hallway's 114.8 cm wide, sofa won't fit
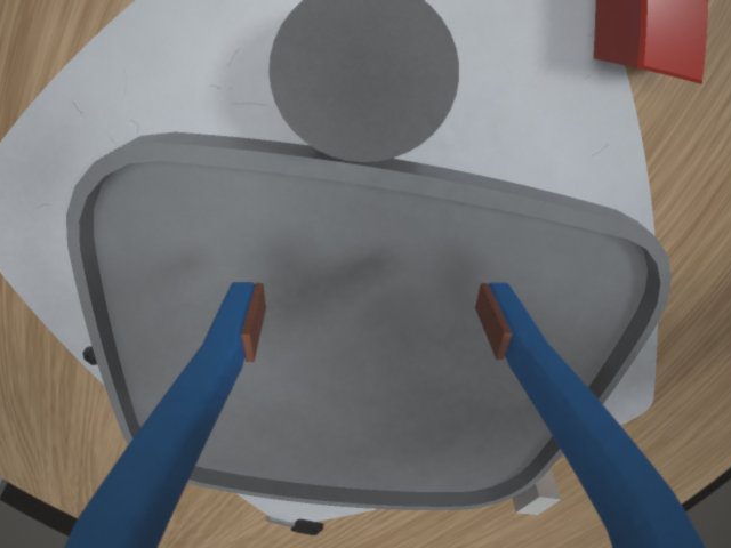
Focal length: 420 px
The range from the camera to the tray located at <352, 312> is 17.6 cm.
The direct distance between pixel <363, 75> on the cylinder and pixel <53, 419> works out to 30.4 cm.
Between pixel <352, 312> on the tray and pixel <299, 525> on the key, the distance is 22.6 cm.
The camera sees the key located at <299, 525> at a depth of 29.3 cm.
